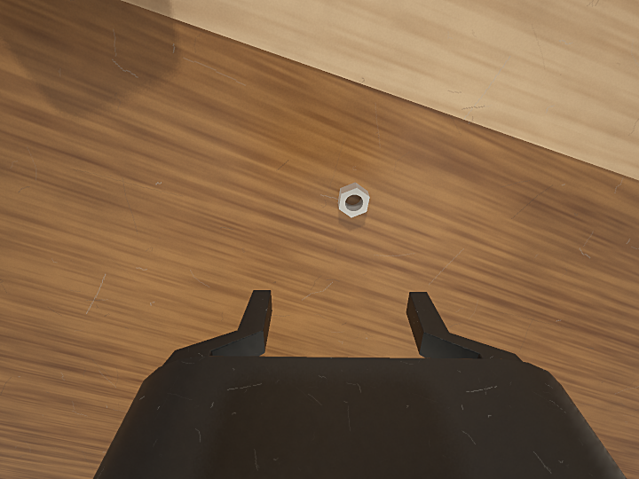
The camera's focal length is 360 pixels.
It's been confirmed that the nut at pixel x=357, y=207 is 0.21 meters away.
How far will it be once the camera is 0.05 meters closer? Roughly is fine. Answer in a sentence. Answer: That comes to 0.16 meters.
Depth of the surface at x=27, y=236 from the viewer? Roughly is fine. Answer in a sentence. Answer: The camera is 0.22 meters from the surface at x=27, y=236.
